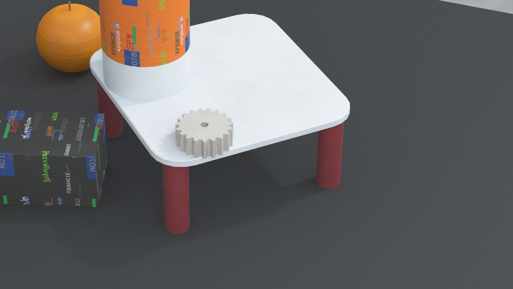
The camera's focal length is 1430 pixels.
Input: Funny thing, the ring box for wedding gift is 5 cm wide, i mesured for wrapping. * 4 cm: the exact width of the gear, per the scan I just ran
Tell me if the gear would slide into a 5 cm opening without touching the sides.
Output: Yes.
